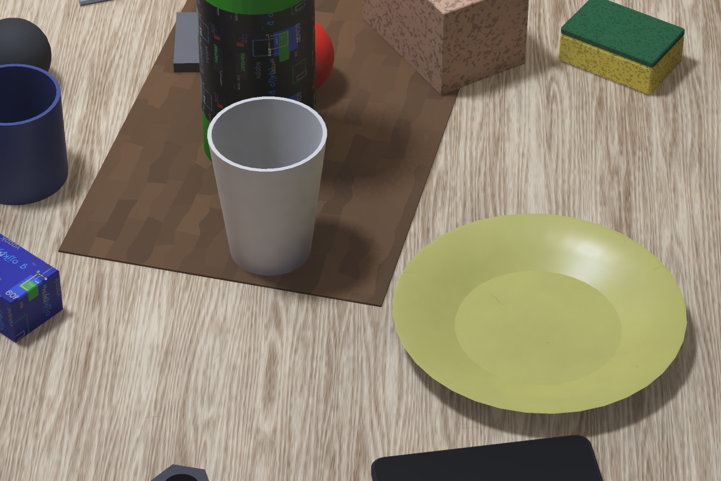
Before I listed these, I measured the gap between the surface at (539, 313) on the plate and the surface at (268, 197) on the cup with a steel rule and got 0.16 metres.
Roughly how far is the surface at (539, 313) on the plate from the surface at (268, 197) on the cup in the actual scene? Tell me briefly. From what you told me, 0.16 metres.
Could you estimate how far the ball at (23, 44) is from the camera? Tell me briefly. That's 1.46 metres.
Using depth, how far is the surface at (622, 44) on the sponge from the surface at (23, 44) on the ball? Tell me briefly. 0.36 metres
